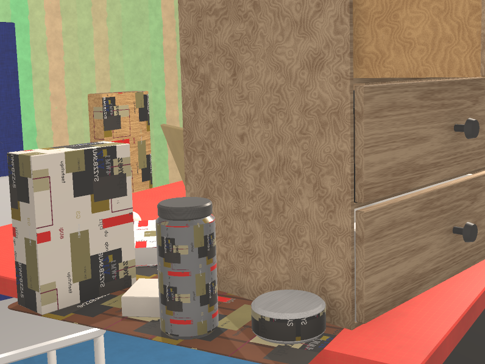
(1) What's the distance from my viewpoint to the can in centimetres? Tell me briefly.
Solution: That's 71.7 cm.
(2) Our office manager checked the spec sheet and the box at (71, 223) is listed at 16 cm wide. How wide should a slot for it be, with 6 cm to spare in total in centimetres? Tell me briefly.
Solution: Going by the figure you gave, it's 22 cm.
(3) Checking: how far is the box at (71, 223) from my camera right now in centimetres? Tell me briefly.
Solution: It's 87.1 cm away.
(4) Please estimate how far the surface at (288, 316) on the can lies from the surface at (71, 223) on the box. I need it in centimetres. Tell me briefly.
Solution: 32.2 cm
